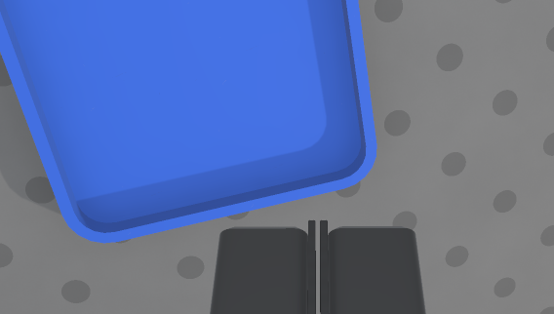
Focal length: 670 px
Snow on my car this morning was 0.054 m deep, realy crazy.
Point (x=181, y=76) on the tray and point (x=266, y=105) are 0.04 m apart.
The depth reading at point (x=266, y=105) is 0.34 m.
